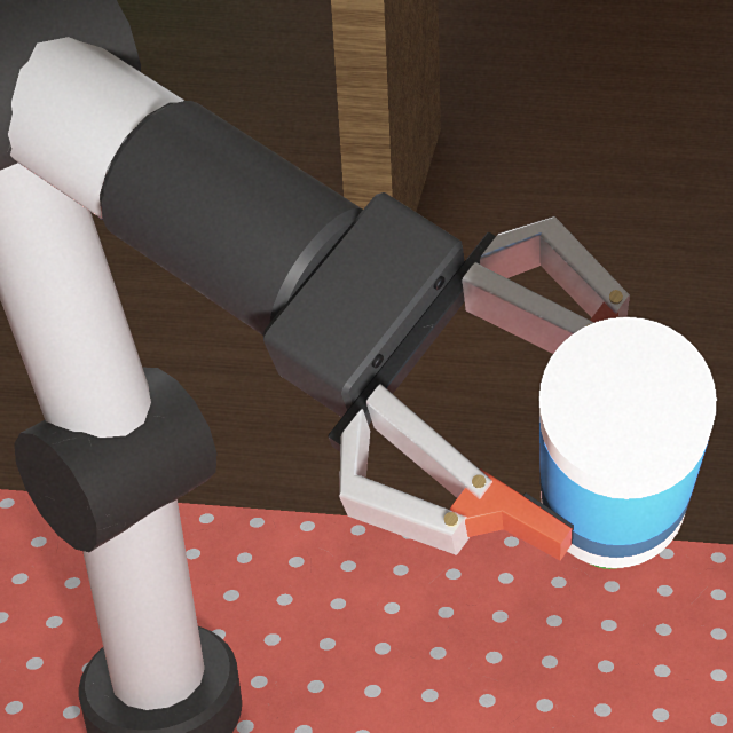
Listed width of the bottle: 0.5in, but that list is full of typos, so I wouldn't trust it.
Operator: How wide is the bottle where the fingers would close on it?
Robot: about 1.9in
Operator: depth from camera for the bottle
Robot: about 17.1in
